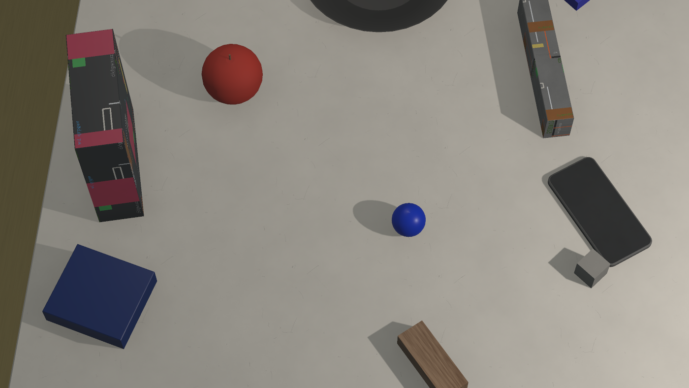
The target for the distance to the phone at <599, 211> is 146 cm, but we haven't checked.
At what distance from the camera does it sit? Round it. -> The depth is 190 cm.
